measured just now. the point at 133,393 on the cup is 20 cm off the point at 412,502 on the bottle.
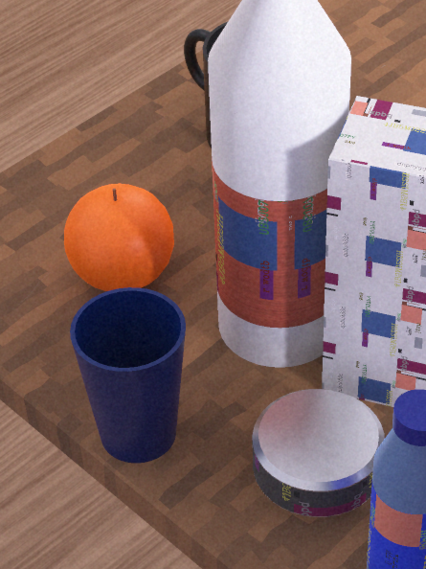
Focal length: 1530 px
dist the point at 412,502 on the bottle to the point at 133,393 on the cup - 20 cm
